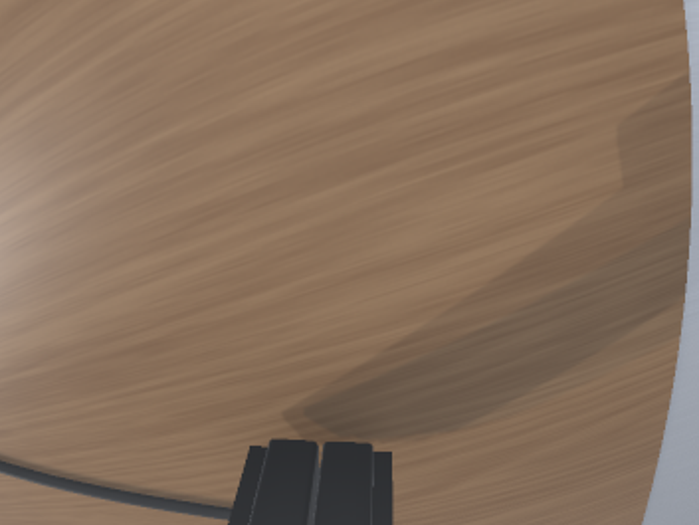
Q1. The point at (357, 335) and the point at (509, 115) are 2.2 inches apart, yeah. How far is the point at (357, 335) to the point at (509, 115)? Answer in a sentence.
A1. I get 2.2 inches.

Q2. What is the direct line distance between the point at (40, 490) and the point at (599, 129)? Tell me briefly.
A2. Straight line: 8.4 inches.

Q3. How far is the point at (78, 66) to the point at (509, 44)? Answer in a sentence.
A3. I get 2.7 inches.

